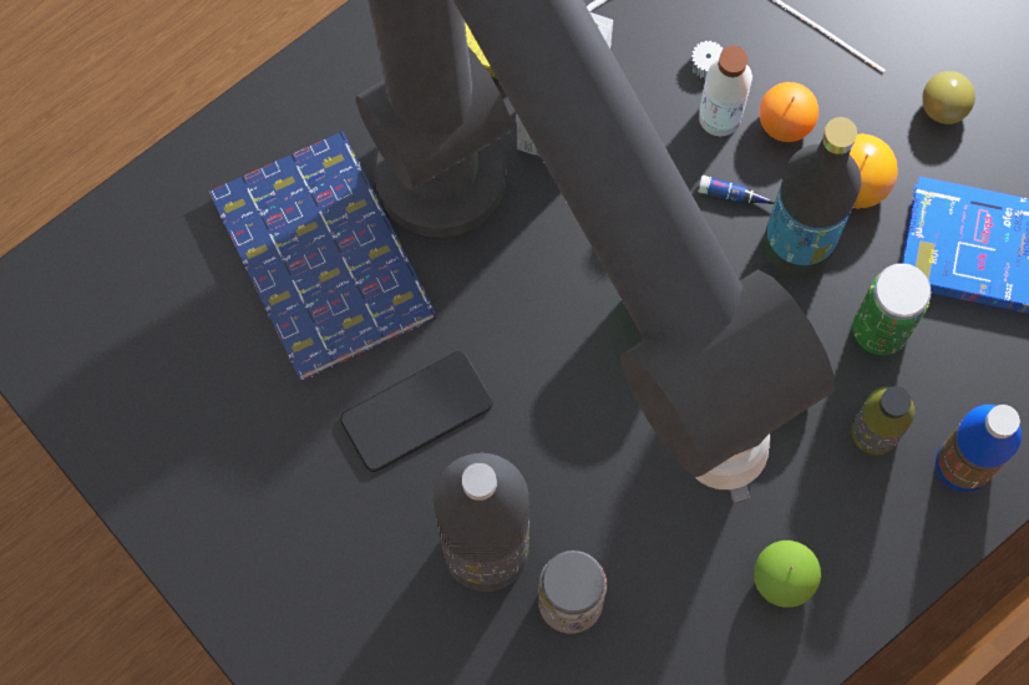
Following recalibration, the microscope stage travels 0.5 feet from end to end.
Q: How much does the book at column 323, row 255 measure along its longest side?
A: about 0.8 feet
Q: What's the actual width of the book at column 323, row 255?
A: about 0.5 feet
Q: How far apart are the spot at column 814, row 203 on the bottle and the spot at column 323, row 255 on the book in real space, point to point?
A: about 1.7 feet
